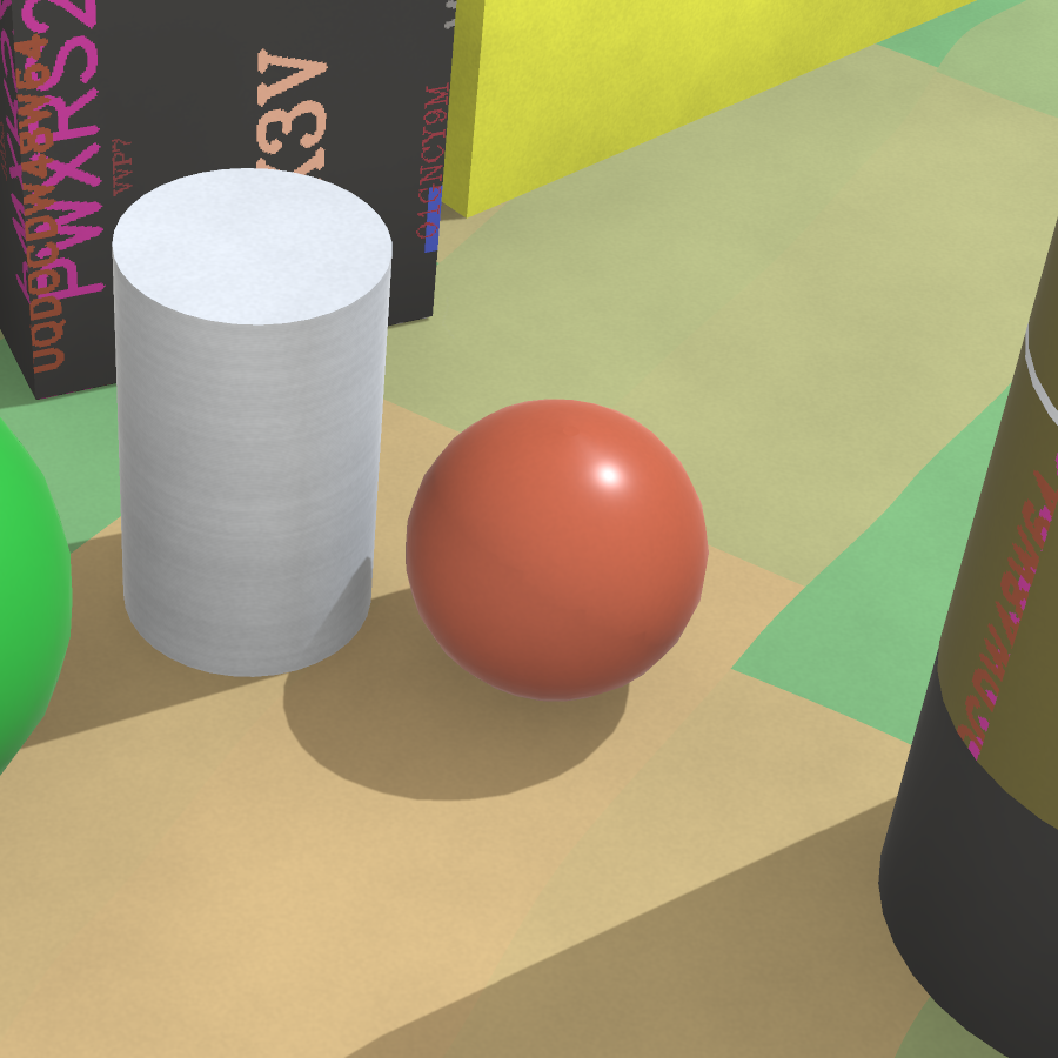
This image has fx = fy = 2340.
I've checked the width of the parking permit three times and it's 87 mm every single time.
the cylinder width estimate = 36 mm
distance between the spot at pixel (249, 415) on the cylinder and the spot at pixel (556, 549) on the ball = 44 mm
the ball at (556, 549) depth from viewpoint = 311 mm
